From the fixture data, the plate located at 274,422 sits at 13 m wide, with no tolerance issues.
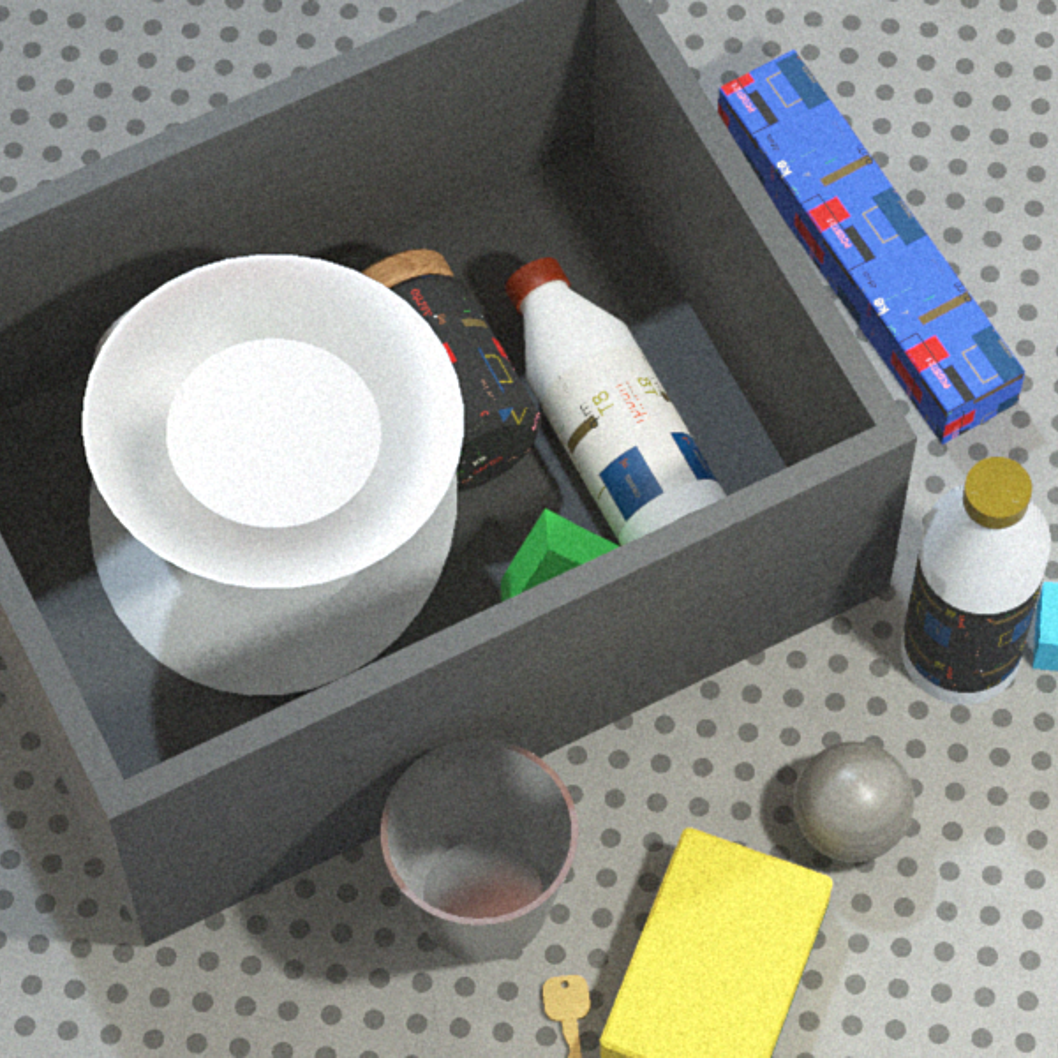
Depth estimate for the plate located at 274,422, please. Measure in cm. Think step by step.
13 m can't be right, so I'll go by the picture.
Real span ≈ 17.4 cm
Endpoints: (85, 421), (462, 421)
Span in pixels = 462 - 85 = 377 px
Focal length ≈ 4020 px
Distance = focal length × real span / span in pixels = 4020 × 17.4 / 377 = 185.5 cm
